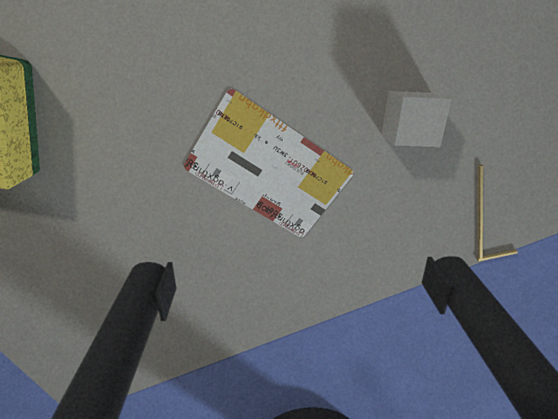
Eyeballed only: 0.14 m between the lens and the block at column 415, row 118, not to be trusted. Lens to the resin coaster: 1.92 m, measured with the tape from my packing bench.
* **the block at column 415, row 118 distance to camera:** 0.18 m.
